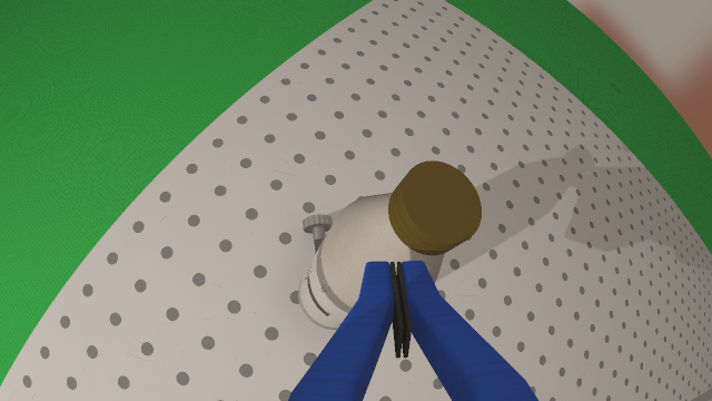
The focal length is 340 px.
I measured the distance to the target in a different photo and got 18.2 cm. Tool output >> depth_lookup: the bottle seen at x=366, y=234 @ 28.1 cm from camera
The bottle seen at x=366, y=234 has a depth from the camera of 28.1 cm.
